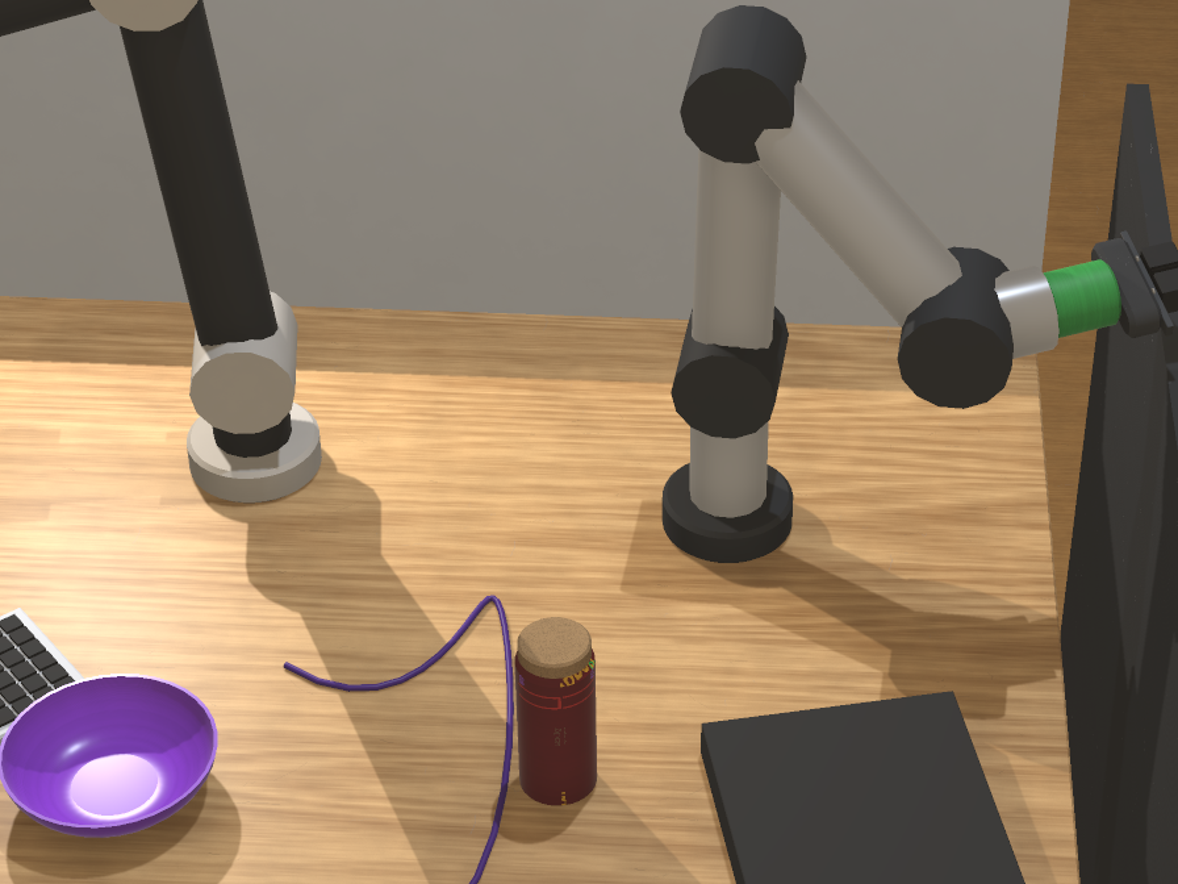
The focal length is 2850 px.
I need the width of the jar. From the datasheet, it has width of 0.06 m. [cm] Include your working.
Actual size ≈ 6.0 cm, as given
So the width is 6.0 cm.
